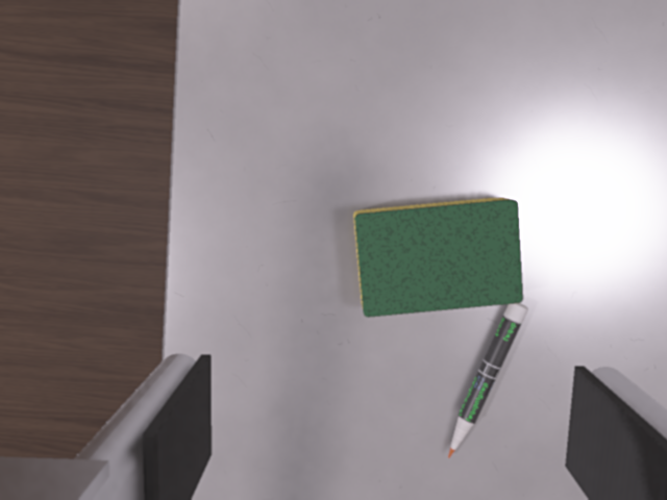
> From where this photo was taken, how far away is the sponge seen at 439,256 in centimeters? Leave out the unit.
39.4
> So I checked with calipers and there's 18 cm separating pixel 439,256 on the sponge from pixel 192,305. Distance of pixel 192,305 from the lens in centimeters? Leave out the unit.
42.5
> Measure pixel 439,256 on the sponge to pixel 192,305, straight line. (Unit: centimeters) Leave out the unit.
18
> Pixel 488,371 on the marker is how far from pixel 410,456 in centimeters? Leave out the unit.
9.1
